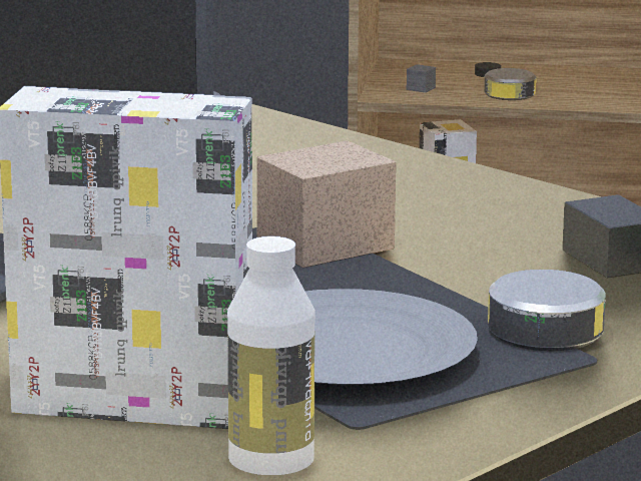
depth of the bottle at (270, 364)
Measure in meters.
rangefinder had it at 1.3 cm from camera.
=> About 1.33 meters, going by the photo. Is 1.3 cm a typo?
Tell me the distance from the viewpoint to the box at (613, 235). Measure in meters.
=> 1.7 meters
